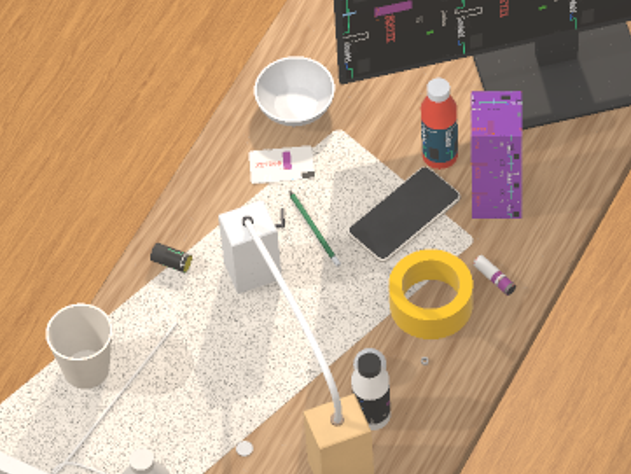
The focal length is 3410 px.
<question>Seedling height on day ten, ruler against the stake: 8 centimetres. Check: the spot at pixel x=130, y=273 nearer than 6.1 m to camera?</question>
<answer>Yes</answer>
